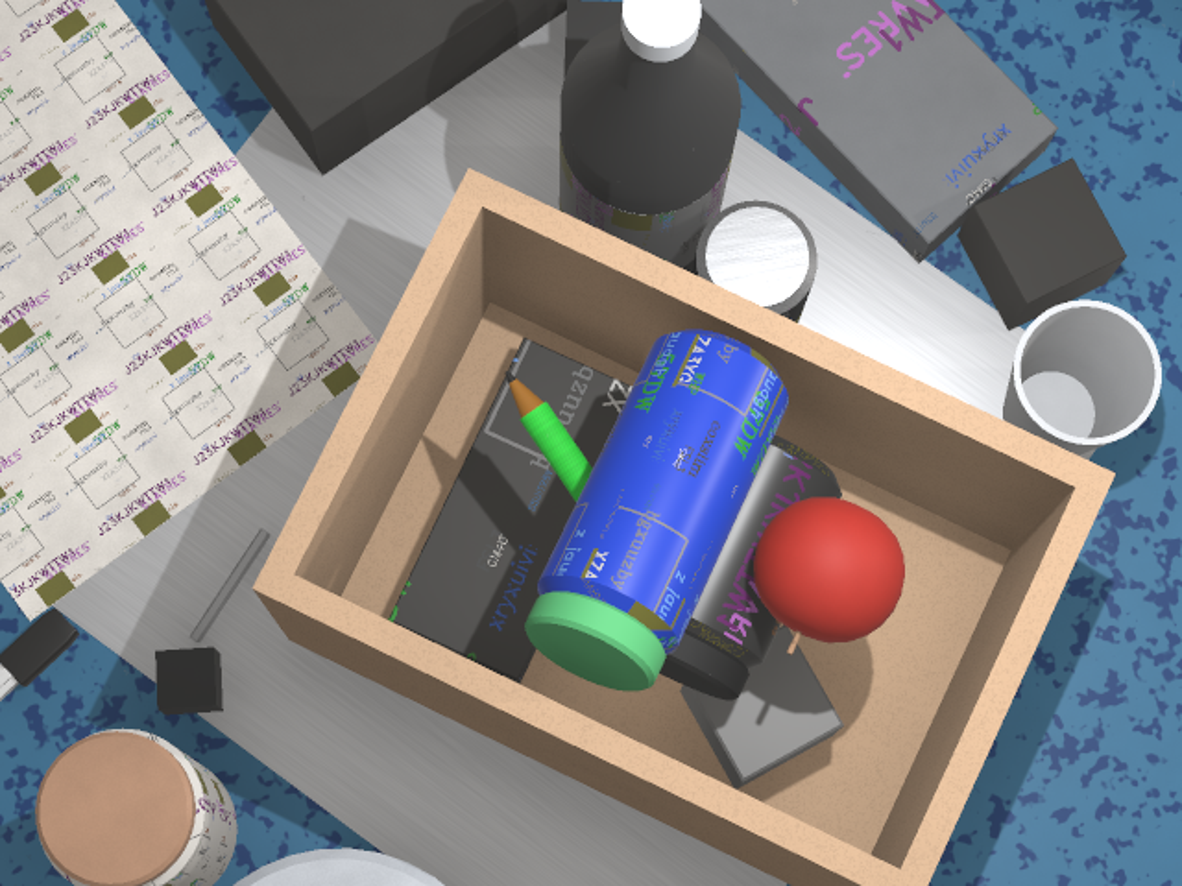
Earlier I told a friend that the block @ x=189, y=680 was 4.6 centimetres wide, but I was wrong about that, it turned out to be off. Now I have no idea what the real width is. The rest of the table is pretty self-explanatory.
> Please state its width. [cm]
~2.9 centimetres.
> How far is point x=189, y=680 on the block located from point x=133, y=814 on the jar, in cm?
~14.3 centimetres.
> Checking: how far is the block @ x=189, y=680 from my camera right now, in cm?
~129.6 centimetres.
